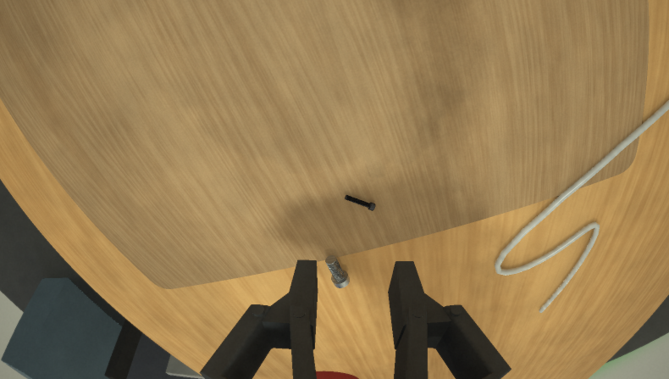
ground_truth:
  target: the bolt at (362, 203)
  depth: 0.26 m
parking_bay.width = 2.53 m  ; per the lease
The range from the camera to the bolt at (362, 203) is 0.26 m.
